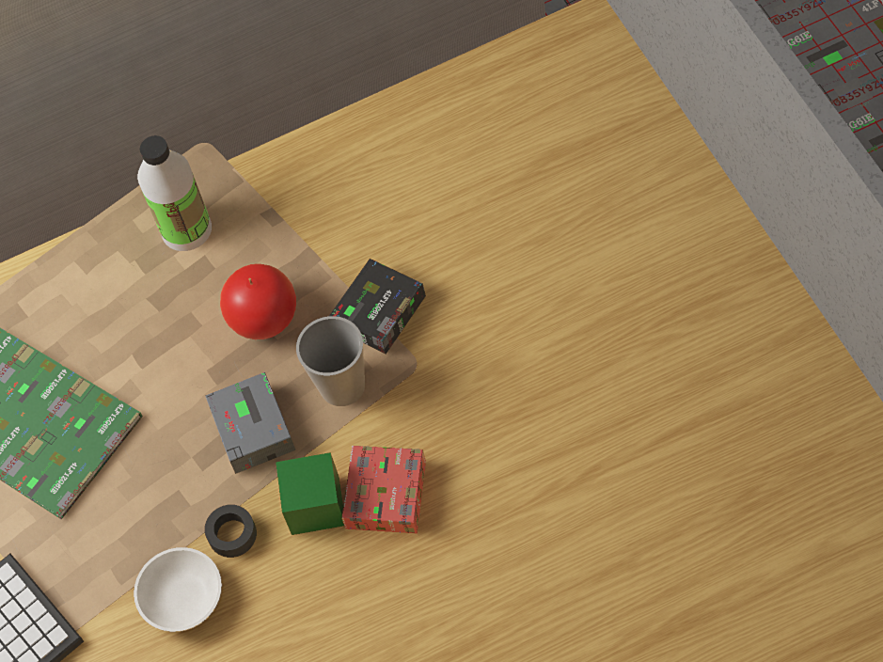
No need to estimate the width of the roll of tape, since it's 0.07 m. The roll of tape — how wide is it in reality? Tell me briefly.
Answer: 0.07 m, going by the figure you gave.
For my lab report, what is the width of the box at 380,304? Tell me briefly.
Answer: 0.11 m
